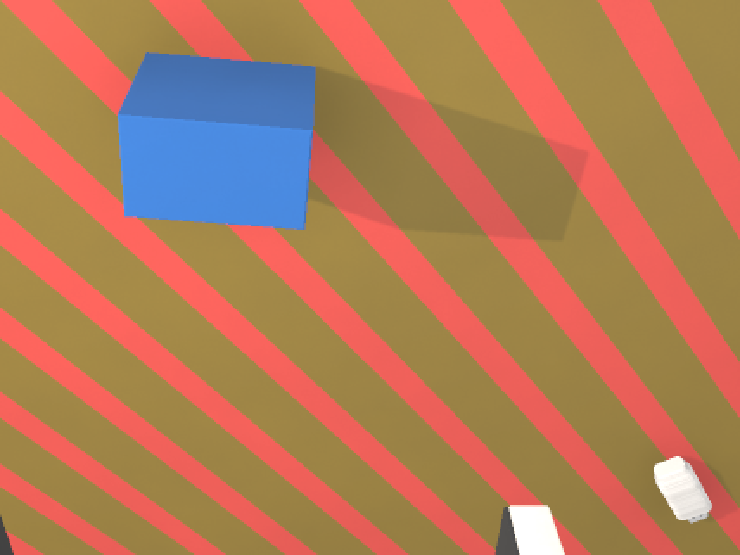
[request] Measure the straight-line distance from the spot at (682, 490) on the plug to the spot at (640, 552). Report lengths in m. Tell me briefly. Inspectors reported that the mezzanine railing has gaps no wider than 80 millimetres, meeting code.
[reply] The distance is about 0.052 meters.
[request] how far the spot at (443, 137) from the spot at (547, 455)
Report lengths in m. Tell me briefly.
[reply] About 0.151 meters apart.
